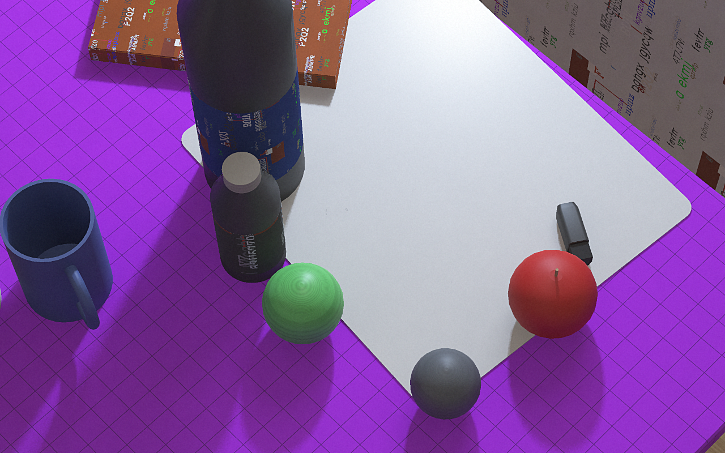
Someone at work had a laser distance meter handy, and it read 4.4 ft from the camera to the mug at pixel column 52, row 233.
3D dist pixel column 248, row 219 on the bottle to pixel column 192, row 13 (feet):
0.5
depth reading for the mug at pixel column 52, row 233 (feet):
4.4
